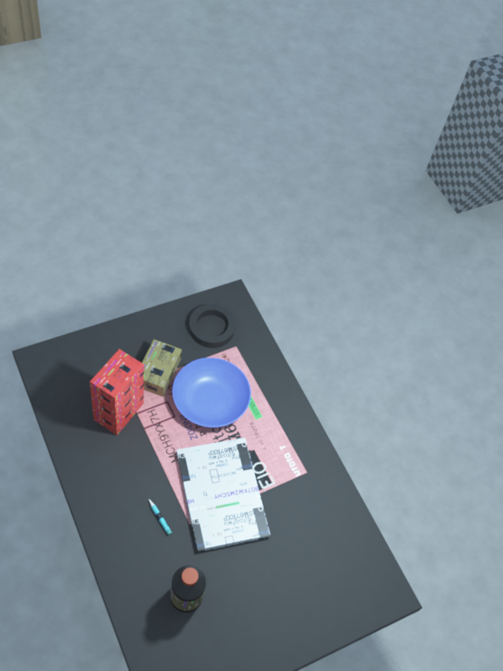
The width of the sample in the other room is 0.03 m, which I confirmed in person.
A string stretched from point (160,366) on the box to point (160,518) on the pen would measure 0.34 m.
